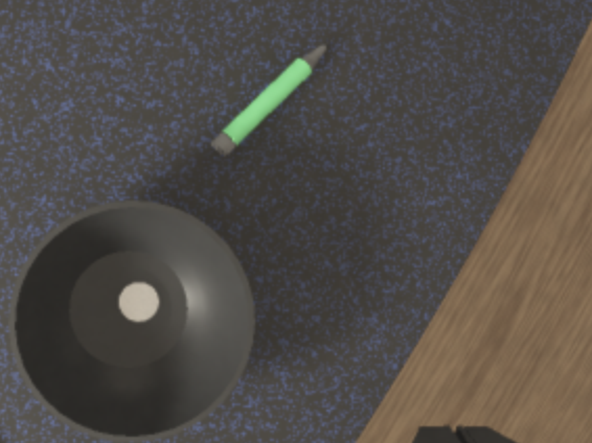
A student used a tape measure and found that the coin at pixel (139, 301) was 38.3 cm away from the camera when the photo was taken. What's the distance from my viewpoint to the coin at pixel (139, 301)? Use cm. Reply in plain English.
38.3 cm.
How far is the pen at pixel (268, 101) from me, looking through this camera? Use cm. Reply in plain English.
39 cm.
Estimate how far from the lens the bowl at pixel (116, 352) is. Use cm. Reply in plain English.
38.3 cm.
